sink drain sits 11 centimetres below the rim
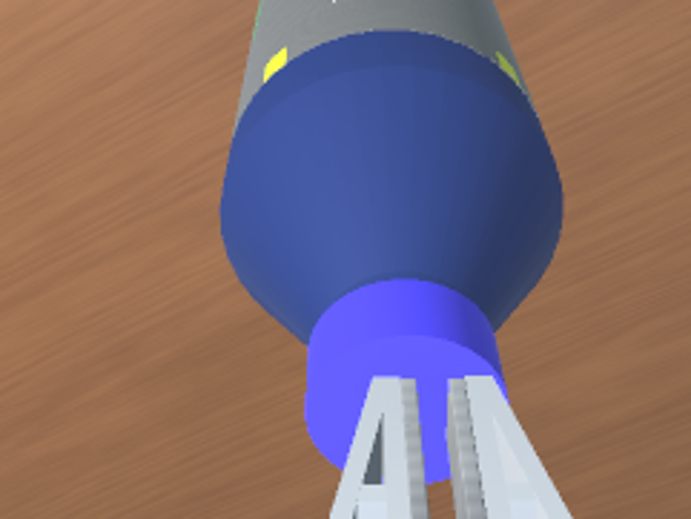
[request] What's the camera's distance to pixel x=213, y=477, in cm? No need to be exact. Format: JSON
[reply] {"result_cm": 40}
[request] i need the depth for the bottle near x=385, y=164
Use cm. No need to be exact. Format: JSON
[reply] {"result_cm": 16}
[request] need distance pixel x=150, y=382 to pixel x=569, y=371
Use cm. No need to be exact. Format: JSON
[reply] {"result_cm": 16}
